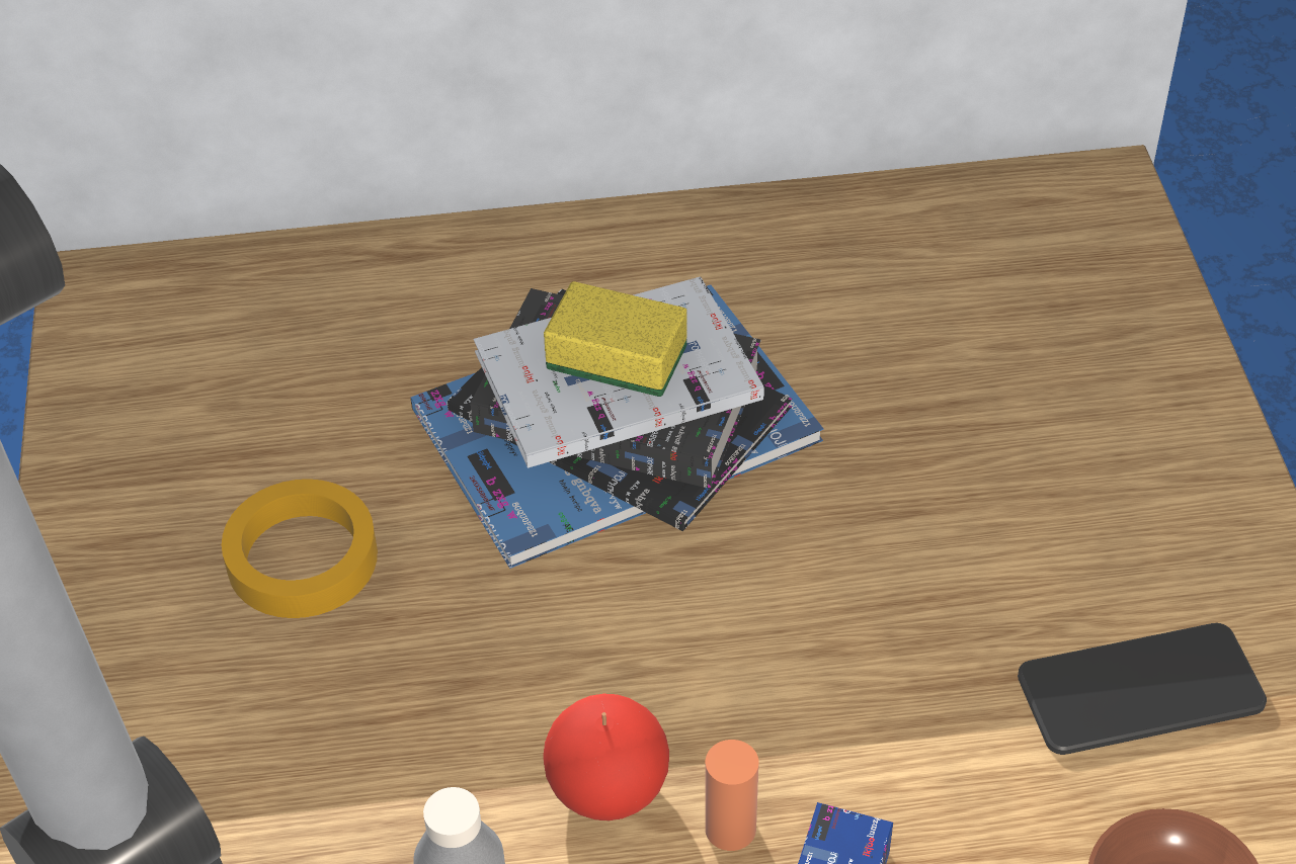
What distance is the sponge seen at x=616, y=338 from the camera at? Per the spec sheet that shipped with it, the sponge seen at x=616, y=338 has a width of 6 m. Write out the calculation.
6 m can't be right, so I'll go by the picture.
Real size ≈ 6.5 cm
Edge pixels: (604, 383), (626, 293)
Apparent size = √((626 - 604)² + (383 - 293)²) = 93 px
Focal length ≈ 2140 px
Depth = focal length × real size / apparent size = 2140 × 6.5 / 93 = 149.6 cm
